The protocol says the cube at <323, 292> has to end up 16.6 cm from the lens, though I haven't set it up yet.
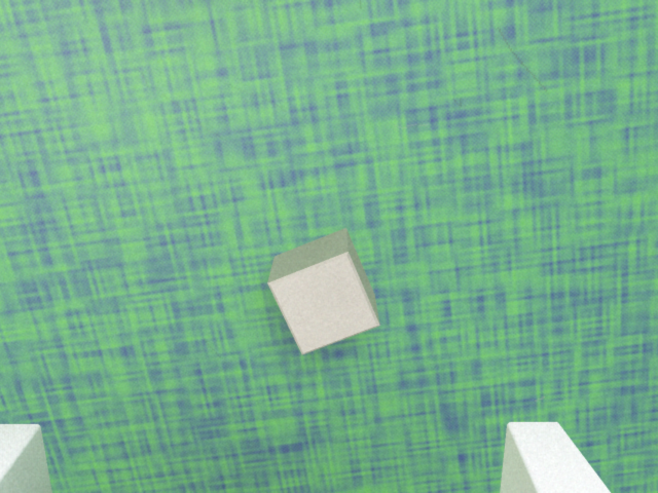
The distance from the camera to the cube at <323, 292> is 21.2 cm.
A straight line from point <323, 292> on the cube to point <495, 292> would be 7.4 cm long.
